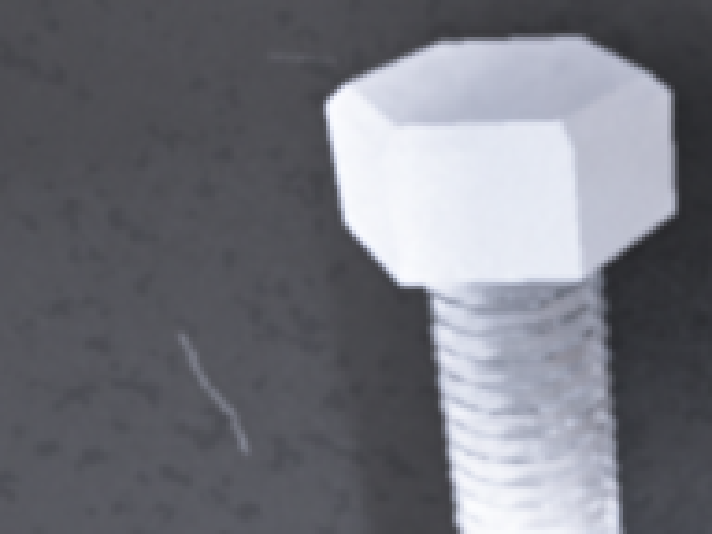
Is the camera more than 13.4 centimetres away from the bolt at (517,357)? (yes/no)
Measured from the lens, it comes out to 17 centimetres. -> yes
